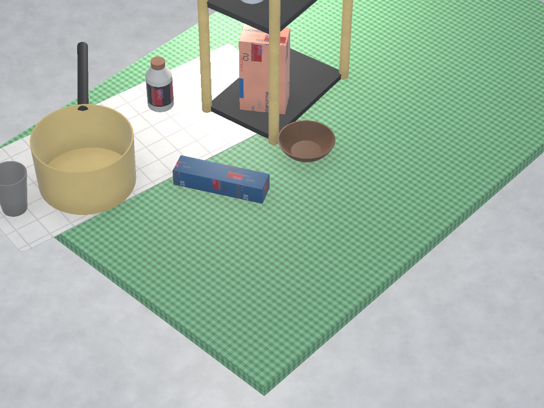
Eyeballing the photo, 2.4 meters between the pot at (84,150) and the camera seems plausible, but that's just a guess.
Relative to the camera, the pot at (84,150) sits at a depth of 2.61 meters.
